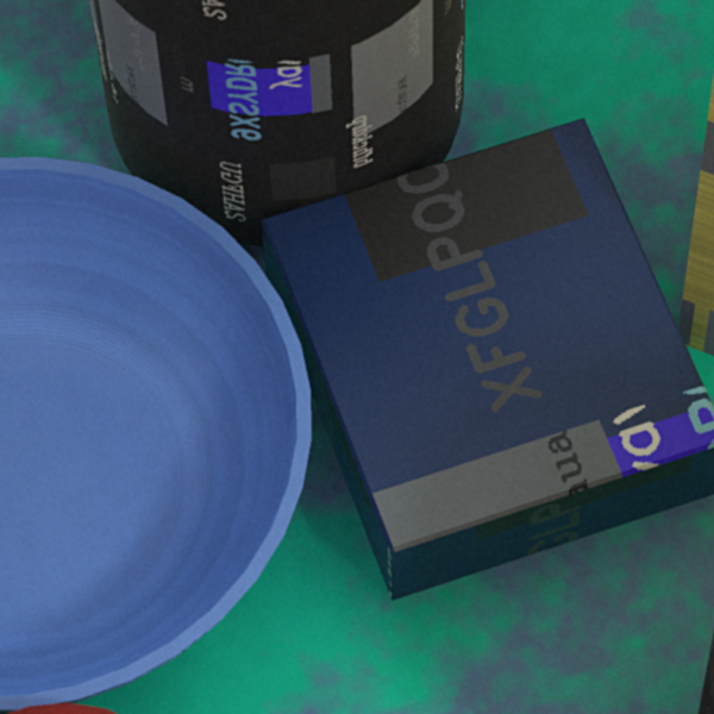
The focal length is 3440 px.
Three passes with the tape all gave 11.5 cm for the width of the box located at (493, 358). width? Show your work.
Physical size = 11.5 cm (from the question)
There's nothing to calculate: the width is 11.5 cm.
